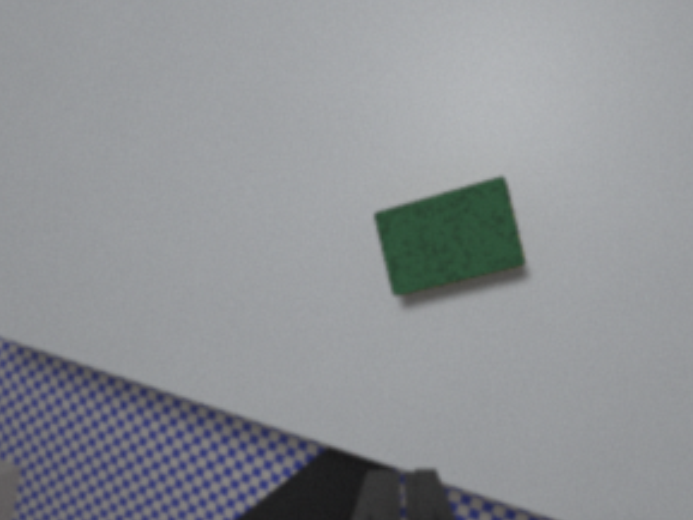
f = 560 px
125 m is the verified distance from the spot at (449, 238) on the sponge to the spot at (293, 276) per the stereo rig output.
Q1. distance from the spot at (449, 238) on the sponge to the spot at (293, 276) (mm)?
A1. I think there's been a mix-up: it looks like 125 mm, not 125 m.

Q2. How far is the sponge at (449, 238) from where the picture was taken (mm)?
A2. around 362 mm

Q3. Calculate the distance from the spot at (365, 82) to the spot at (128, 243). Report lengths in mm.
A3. around 228 mm

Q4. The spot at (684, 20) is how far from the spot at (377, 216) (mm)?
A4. around 225 mm

